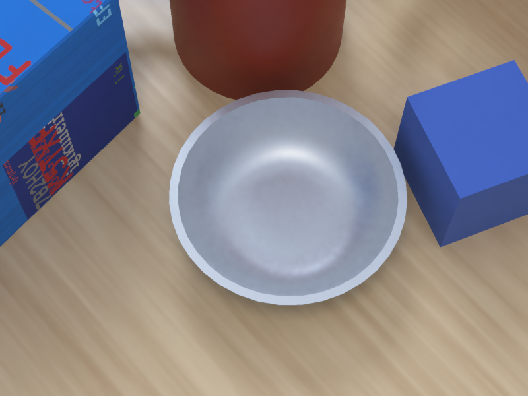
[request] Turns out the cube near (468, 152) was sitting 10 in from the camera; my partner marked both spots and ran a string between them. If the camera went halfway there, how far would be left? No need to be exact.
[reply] 5 in
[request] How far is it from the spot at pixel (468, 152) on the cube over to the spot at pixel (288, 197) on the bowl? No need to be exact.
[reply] 2 in
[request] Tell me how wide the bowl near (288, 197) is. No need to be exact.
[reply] 2 in
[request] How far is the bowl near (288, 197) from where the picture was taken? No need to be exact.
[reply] 11 in
